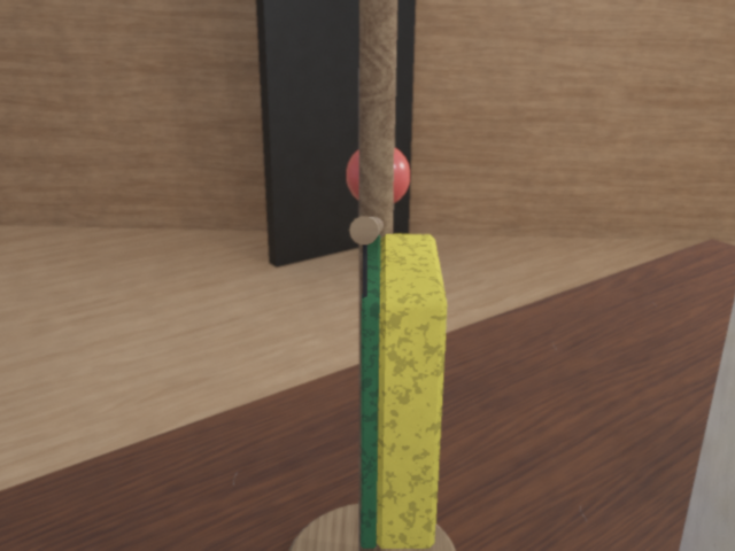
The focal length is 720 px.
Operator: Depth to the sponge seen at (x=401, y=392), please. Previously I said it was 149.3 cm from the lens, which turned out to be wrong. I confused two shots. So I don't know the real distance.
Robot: 24.4 cm
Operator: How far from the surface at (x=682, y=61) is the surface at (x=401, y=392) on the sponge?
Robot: 296.5 cm
